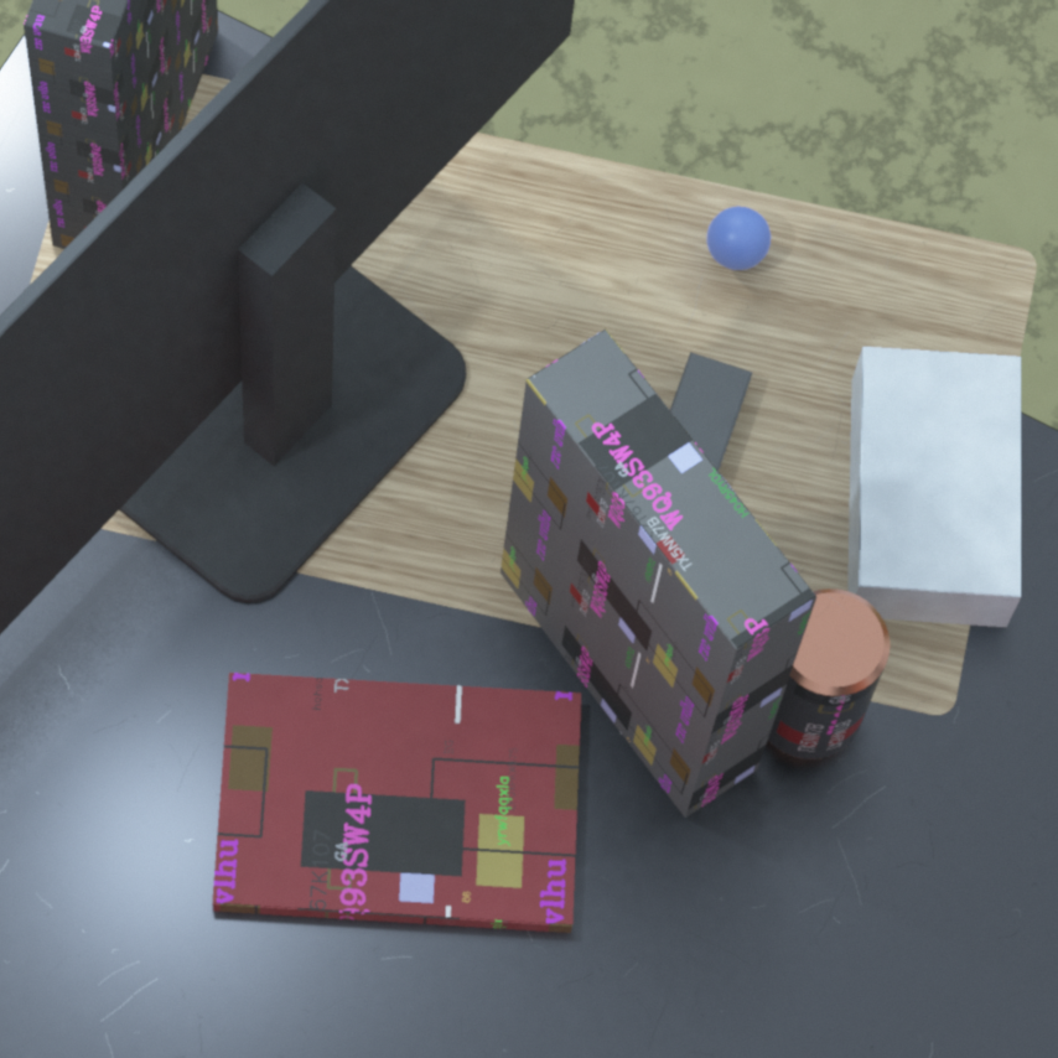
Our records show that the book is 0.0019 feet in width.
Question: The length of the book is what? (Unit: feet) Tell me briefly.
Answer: About 0.7 feet.

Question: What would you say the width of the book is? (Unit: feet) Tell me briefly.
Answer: It looks closer to 0.5 feet, so I'd double-check that 0.0019 feet.

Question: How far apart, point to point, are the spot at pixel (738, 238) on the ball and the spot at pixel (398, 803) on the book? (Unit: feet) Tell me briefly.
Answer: ~1.4 feet

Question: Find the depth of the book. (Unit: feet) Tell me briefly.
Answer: Maybe 7.5 feet.

